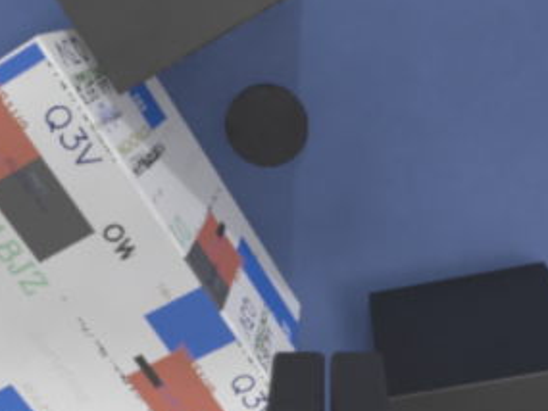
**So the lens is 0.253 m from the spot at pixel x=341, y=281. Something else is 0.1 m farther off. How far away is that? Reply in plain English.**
Going by the figure you gave, it's 0.353 m.

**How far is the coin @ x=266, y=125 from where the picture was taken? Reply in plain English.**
0.234 m from the camera.

